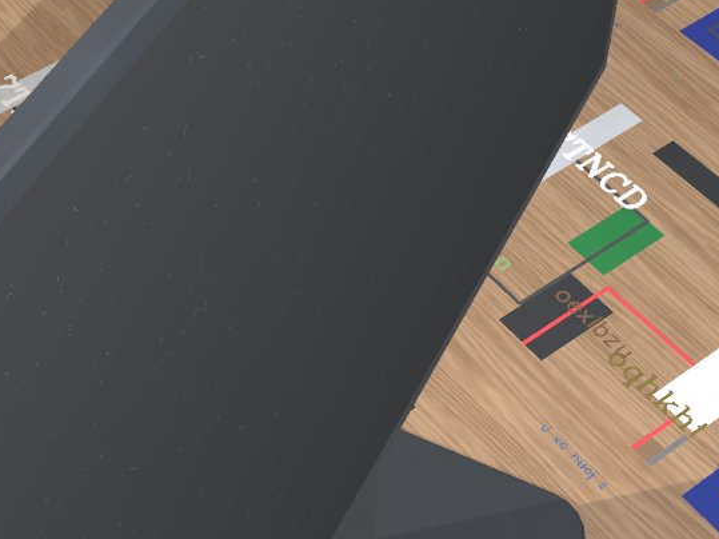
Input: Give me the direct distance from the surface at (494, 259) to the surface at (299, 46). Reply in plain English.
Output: The distance from the surface at (494, 259) to the surface at (299, 46) is 13.3 inches.
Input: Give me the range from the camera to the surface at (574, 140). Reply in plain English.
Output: The range from the camera to the surface at (574, 140) is 38 inches.
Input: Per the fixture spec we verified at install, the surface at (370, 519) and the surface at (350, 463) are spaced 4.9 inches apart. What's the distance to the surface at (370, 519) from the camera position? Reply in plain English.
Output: The camera depth at the surface at (370, 519) is 28 inches.
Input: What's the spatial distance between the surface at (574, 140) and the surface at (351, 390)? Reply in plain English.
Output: Straight-line distance, the surface at (574, 140) to the surface at (351, 390): 17.7 inches.
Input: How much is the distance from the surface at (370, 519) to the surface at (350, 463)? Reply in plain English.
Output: The 3D distance between the surface at (370, 519) and the surface at (350, 463) comes to 4.9 inches.
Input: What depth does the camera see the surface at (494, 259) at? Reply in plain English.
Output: The z-distance from the camera to the surface at (494, 259) is 28 inches.
